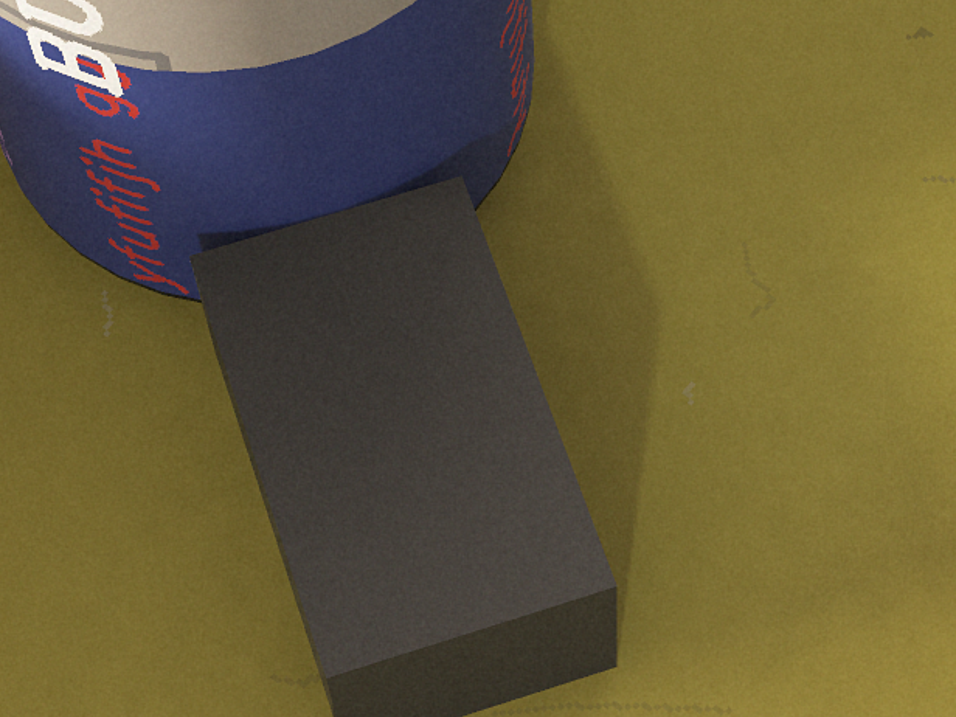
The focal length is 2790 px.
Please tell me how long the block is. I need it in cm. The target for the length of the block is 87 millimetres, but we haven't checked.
5.8
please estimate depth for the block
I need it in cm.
29.9
